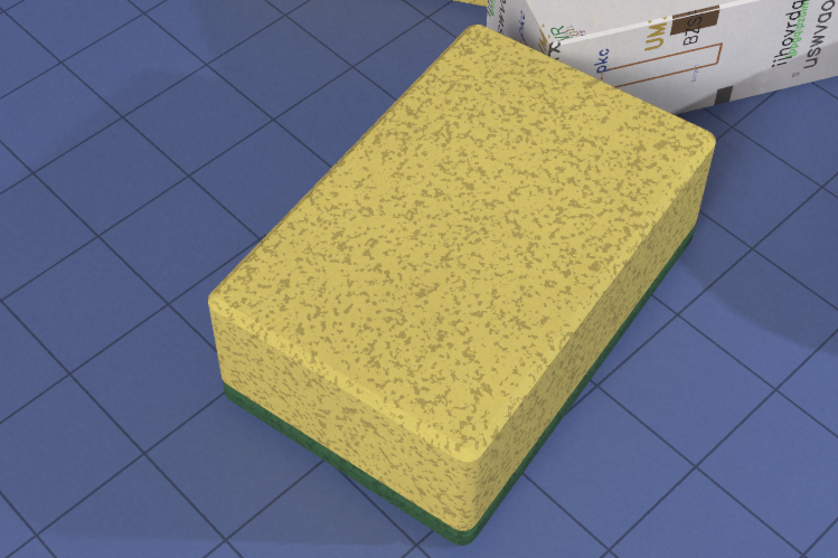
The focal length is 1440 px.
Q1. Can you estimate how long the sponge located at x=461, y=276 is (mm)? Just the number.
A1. 111

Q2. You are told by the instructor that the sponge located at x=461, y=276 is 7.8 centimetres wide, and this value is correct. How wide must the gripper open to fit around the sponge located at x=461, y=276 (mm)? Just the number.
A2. 78

